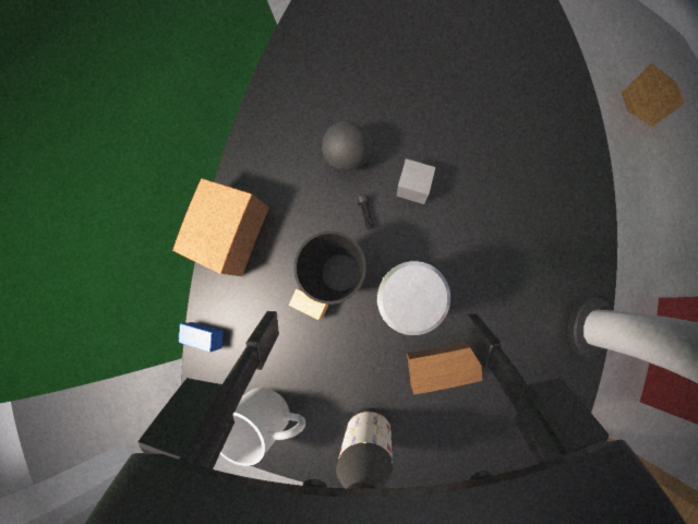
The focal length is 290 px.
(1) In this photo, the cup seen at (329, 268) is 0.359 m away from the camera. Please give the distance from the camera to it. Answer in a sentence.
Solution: The cup seen at (329, 268) has a depth from the camera of 0.359 m.
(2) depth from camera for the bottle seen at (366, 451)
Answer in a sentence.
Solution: The camera is separated from the bottle seen at (366, 451) by 0.228 m.
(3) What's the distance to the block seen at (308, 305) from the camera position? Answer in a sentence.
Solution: The depth of the block seen at (308, 305) is 0.337 m.
